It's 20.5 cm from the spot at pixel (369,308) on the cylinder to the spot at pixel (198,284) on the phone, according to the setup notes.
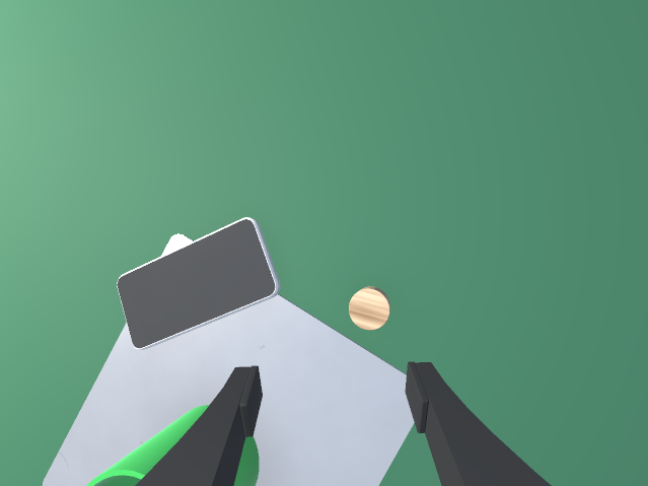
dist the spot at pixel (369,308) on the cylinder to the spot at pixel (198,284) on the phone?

20.5 cm.

